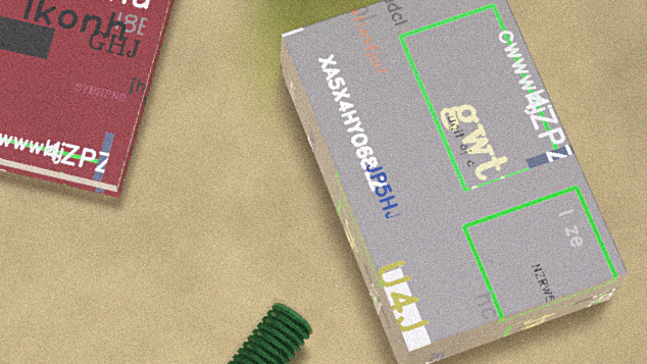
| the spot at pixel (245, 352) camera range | 81.5 centimetres |
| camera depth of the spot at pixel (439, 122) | 83.6 centimetres |
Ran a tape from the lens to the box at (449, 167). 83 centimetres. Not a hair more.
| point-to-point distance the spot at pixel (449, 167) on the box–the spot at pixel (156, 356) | 13.9 centimetres |
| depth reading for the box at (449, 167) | 83 centimetres |
